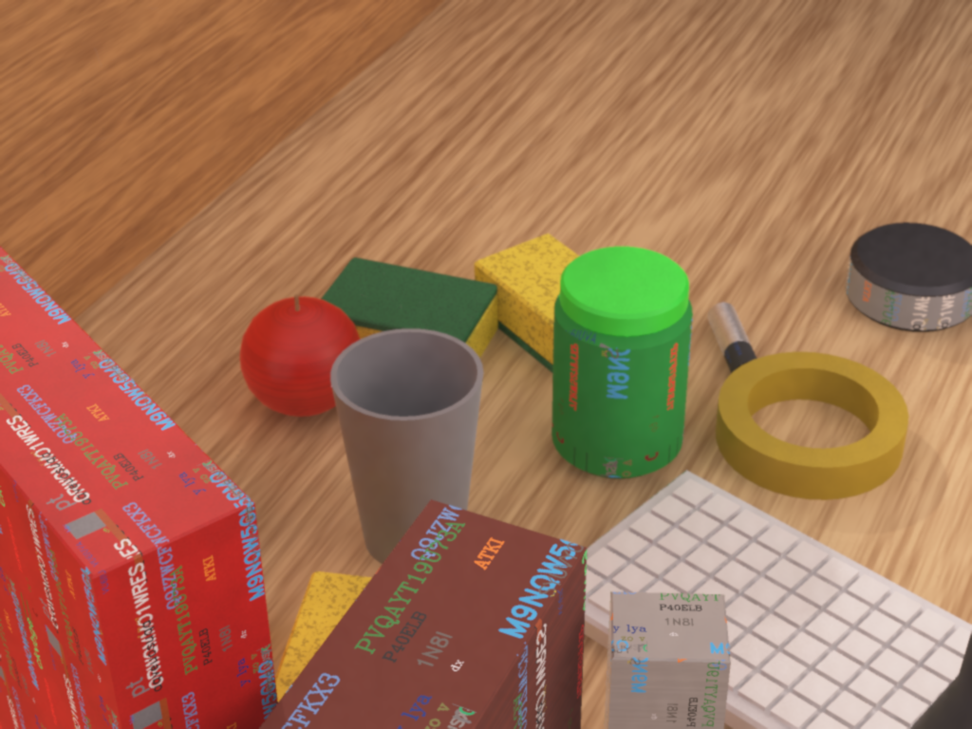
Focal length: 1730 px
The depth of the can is 110 centimetres.
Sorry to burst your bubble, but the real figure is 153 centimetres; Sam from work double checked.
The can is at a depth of 153 centimetres.
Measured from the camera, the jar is 131 centimetres away.
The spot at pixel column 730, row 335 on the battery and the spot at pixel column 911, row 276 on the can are 17 centimetres apart.
